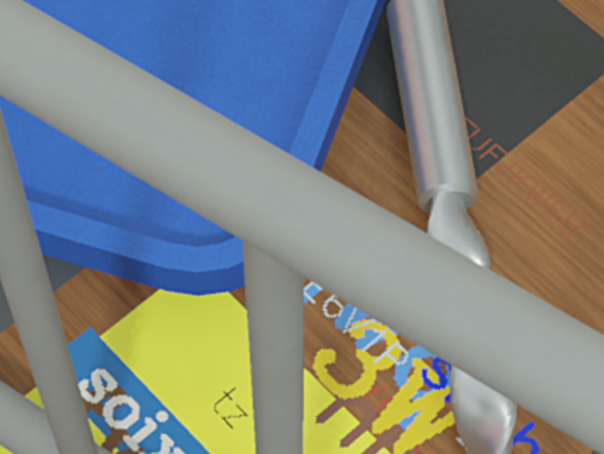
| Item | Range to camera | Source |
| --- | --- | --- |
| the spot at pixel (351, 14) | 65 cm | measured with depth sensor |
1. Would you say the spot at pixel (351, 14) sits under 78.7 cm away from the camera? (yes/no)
Yes
